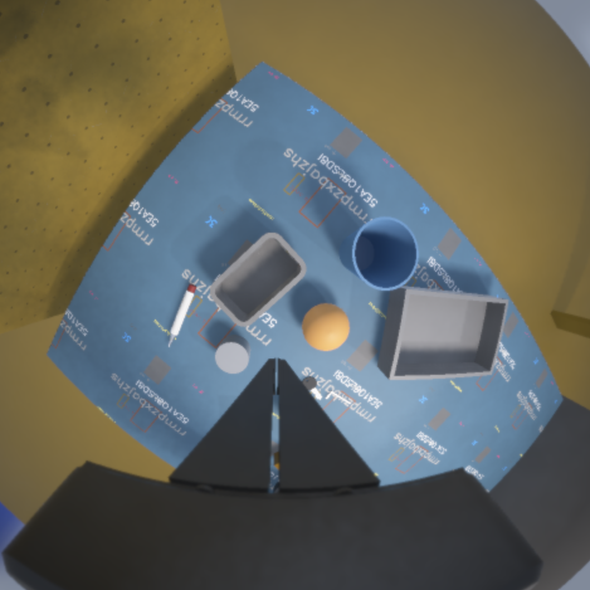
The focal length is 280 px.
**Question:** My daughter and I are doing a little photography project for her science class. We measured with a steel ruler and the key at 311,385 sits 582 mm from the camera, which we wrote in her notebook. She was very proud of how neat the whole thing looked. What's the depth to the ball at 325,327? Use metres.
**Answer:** about 0.479 m

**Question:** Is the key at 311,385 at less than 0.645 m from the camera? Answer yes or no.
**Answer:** yes

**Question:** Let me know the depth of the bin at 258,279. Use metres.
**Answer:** about 0.54 m

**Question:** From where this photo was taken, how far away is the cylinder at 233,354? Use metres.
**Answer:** about 0.512 m

